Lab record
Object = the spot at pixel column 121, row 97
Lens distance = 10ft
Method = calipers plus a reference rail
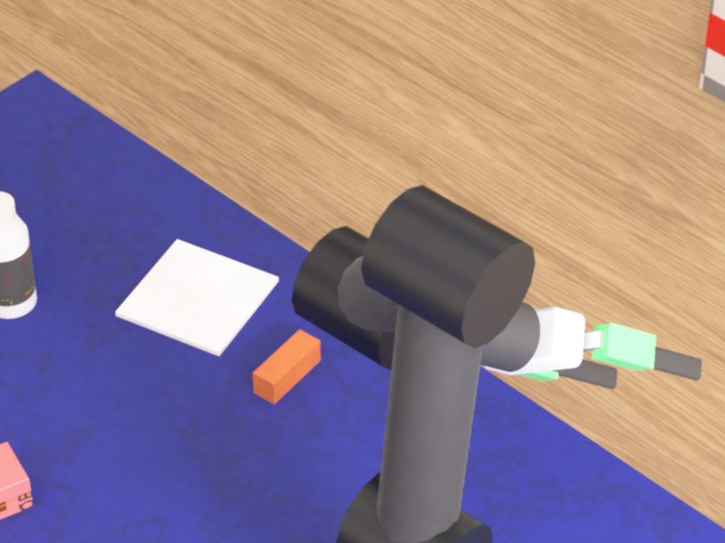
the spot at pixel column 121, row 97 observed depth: 10ft.
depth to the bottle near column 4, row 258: 6ft.
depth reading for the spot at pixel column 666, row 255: 9ft.
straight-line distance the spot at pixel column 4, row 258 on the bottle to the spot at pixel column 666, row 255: 4ft.
